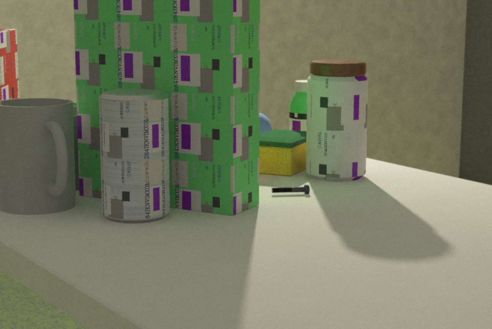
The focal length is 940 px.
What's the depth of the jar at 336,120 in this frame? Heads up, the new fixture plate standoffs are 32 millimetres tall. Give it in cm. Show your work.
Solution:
Physical size ≈ 6.9 cm
Edges: (307, 120), (367, 121)
Size in pixels = √((367 − 307)² + (121 − 120)²) = 60 px
Depth = focal length × physical size / size in pixels = 940 × 6.9 / 60 = 108.1 cm
